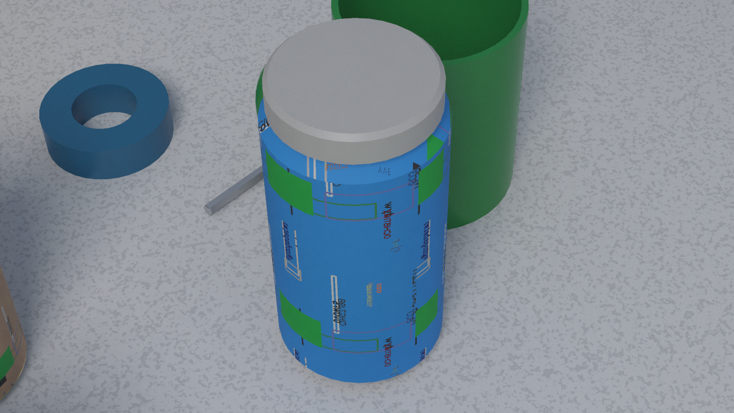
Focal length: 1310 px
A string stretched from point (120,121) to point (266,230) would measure 107 mm.
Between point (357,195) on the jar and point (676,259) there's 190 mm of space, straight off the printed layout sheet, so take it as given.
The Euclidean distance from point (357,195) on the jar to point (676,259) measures 190 mm.
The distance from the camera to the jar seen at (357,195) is 440 mm.
